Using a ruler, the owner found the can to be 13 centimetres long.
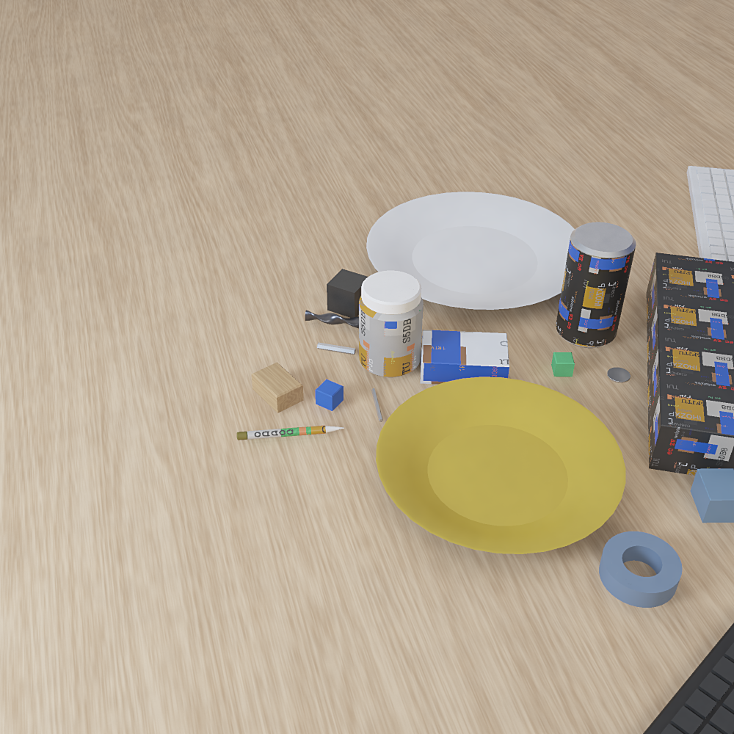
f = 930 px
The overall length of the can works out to 13 centimetres.
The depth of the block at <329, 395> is 89.9 centimetres.
